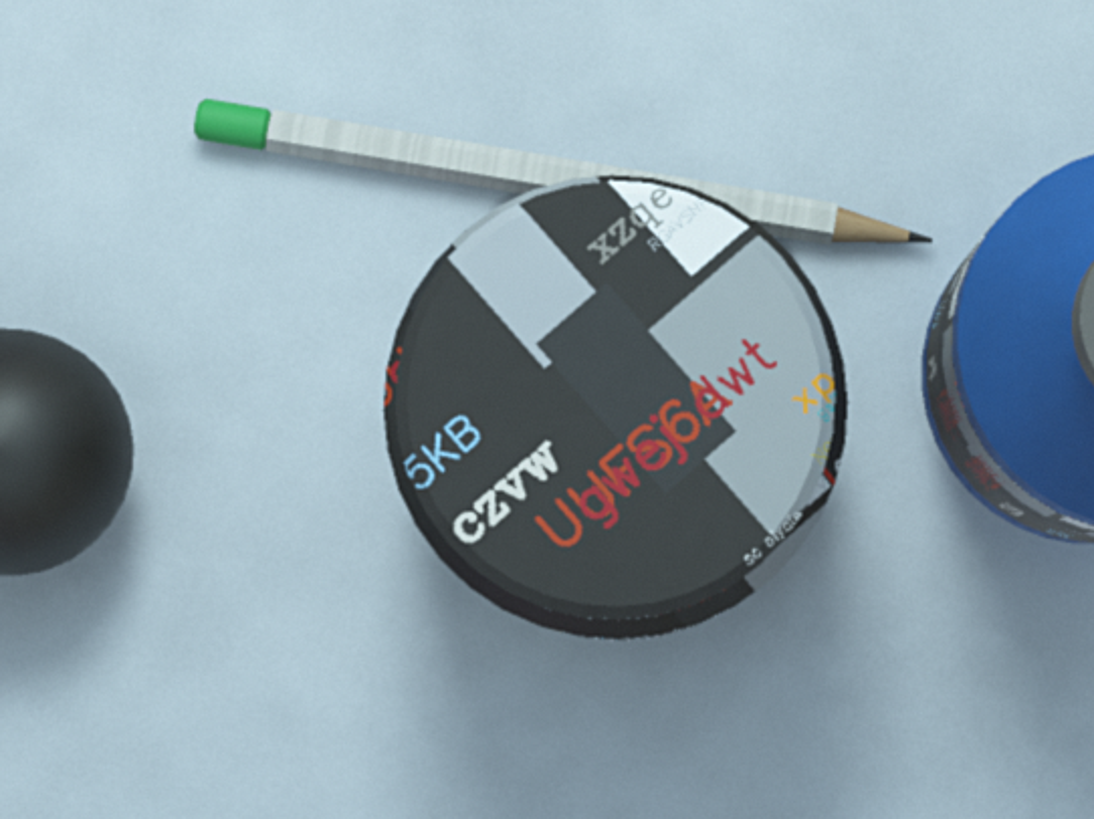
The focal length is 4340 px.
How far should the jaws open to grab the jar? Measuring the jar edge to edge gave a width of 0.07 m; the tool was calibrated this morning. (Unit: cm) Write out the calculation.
Actual span ≈ 7.0 cm, as given
No estimate is needed, so the answer is 7.0 cm.
